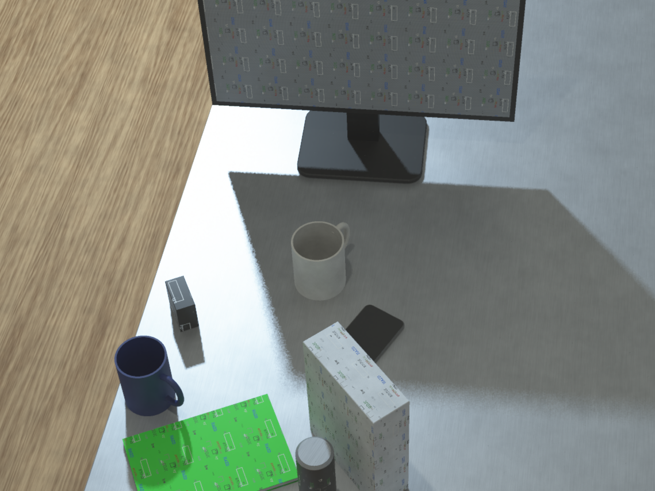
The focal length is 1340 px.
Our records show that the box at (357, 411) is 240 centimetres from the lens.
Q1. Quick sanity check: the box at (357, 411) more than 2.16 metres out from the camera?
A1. Yes

